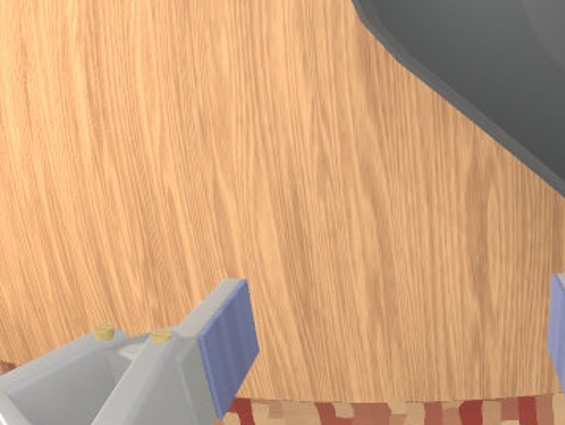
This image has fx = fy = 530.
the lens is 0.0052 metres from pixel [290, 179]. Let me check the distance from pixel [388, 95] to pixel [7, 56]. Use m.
0.24 metres
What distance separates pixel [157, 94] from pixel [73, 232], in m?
0.11 metres
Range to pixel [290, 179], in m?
0.0052 metres can't be right. It looks like about 0.27 metres.
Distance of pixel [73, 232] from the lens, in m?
0.32 metres
